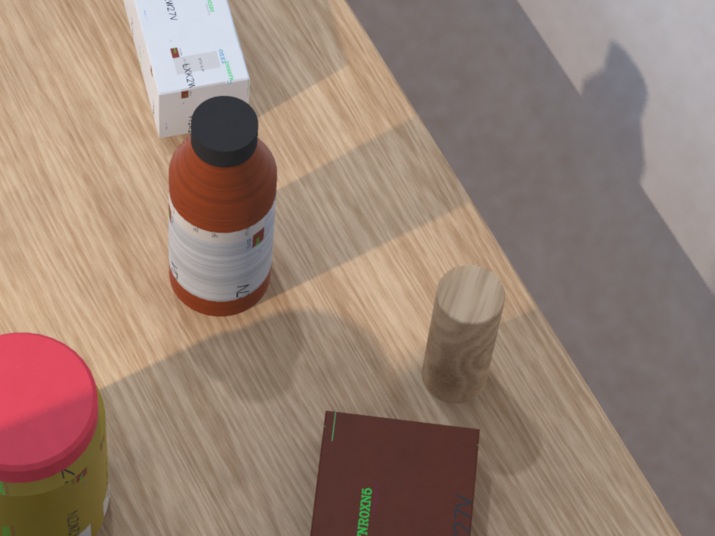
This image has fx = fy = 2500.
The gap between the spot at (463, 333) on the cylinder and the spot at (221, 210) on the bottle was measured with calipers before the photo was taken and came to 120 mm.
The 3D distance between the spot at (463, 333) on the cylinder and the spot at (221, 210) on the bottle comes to 120 mm.
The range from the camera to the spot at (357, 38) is 1270 mm.
